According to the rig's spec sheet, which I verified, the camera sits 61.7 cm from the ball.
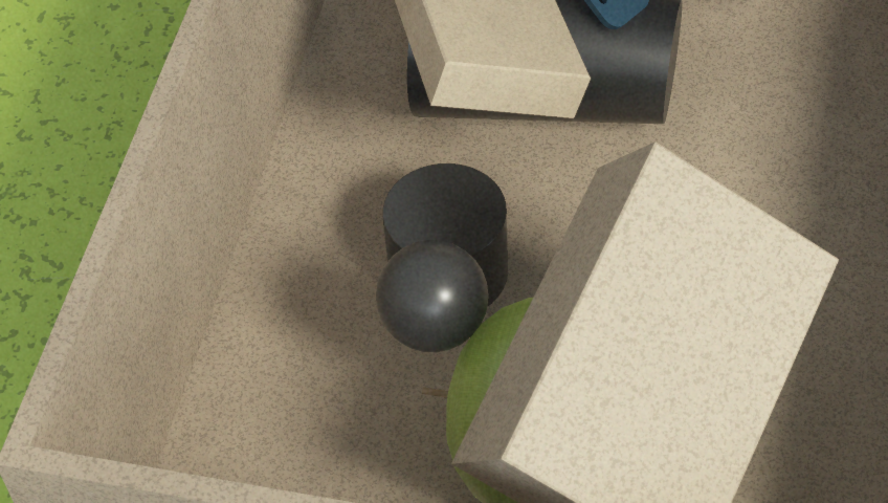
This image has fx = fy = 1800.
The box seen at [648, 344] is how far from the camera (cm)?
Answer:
55.8 cm
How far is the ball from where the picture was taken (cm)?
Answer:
61.7 cm
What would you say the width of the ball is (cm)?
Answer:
3.9 cm
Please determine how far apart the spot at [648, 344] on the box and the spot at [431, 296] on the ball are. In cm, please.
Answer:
9.1 cm
